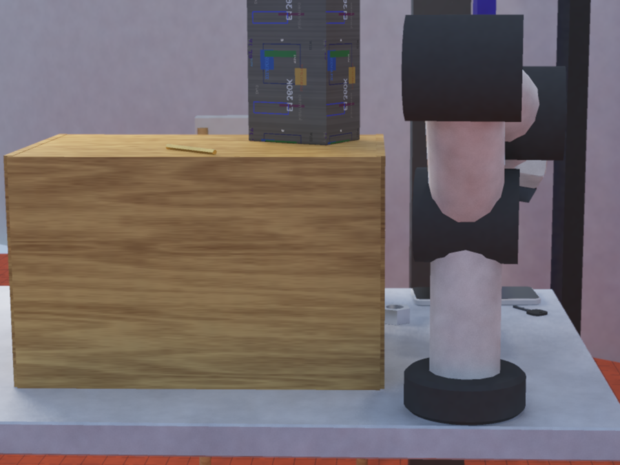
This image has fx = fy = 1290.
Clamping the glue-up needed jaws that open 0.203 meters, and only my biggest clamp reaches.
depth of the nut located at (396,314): 1.443 meters.
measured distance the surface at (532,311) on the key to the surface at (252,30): 0.479 meters.
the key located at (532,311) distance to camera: 1.494 meters.
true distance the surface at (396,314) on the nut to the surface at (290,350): 0.274 meters.
